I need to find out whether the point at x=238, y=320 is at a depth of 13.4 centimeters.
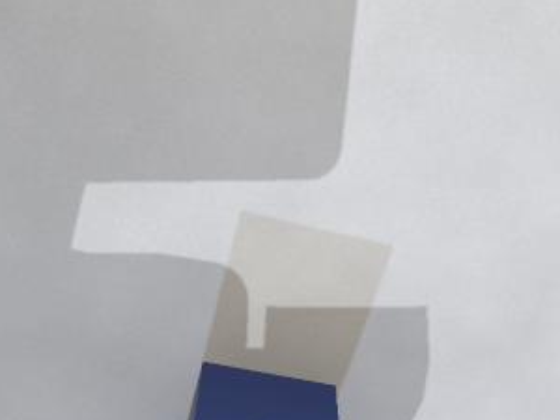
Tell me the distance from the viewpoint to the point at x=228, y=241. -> 16.8 centimeters
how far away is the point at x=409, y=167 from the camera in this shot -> 16 centimeters
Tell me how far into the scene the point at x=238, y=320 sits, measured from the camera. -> 17.6 centimeters
